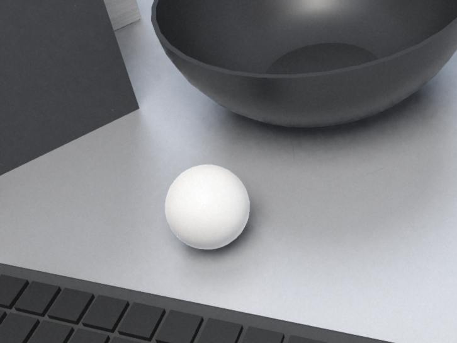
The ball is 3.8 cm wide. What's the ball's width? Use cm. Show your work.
Physical size = 3.8 cm (from the question)
There's nothing to calculate: the width is 3.8 cm.
